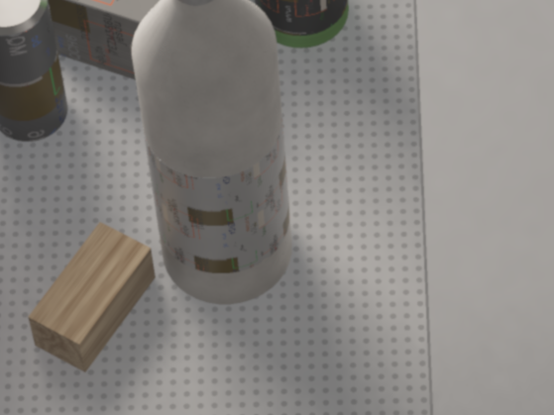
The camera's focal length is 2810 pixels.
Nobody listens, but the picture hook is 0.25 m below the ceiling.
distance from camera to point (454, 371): 2.7 m
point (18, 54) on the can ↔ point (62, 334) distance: 0.2 m
